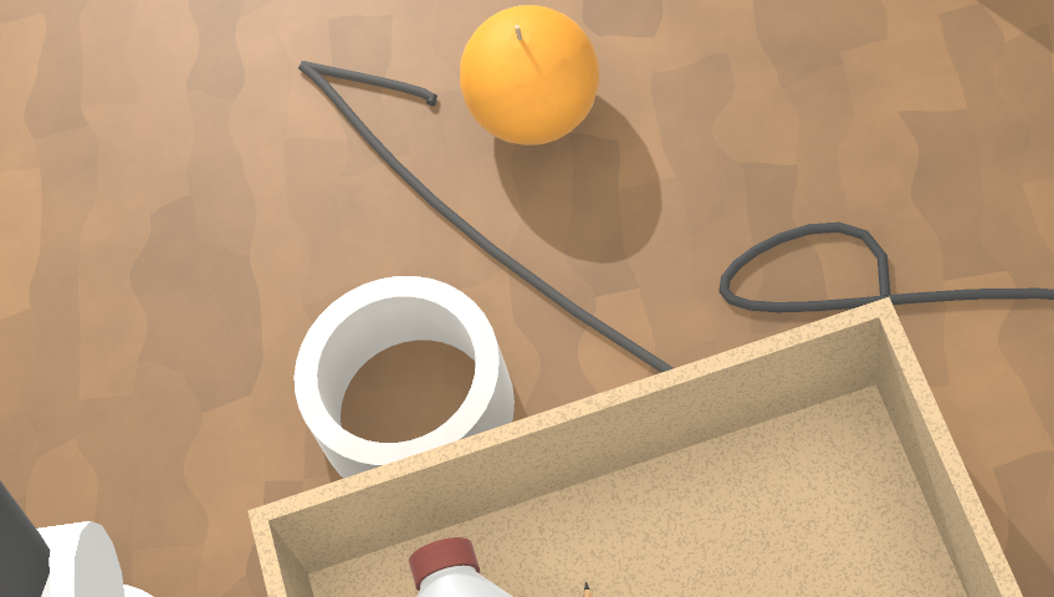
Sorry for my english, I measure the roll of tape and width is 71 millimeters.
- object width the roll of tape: 71 millimeters
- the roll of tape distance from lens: 683 millimeters
